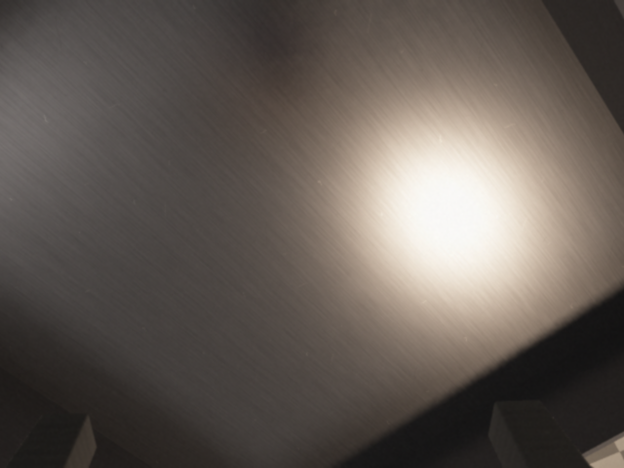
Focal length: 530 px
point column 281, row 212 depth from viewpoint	20.8 centimetres.
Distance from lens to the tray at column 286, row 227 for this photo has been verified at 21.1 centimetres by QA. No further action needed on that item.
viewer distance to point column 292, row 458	27 centimetres.
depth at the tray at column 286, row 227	21.1 centimetres.
